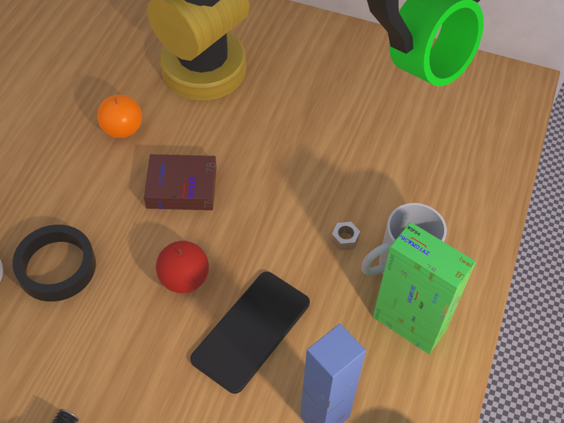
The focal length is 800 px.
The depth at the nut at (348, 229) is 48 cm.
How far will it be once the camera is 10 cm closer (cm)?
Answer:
It works out to 38 cm.
